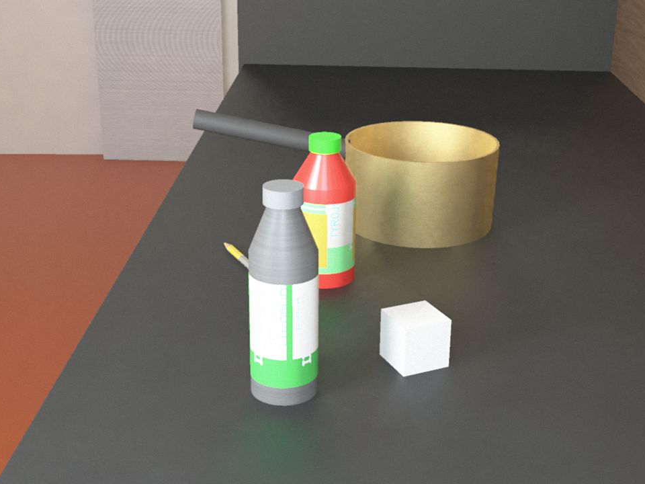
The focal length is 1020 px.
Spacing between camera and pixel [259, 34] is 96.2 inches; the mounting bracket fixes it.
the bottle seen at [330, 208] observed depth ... 46.4 inches
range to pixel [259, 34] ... 96.2 inches
